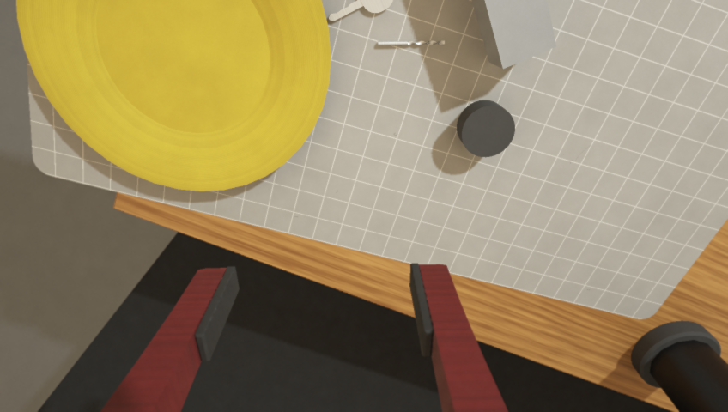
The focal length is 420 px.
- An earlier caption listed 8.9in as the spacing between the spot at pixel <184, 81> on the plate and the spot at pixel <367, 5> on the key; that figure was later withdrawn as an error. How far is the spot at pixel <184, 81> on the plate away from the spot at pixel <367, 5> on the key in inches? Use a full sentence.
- The spot at pixel <184, 81> on the plate and the spot at pixel <367, 5> on the key are 6.5in apart.
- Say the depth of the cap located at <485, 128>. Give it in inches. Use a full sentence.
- The distance between the lens and the cap located at <485, 128> is 14in.
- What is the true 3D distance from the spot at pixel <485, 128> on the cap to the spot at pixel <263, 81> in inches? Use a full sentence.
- In the real scene, the spot at pixel <485, 128> on the cap and the spot at pixel <263, 81> are separated by 7.5in, point to point.
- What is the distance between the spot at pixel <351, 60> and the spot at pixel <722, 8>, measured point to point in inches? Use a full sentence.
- Going straight from the spot at pixel <351, 60> to the spot at pixel <722, 8> covers 11.8in.
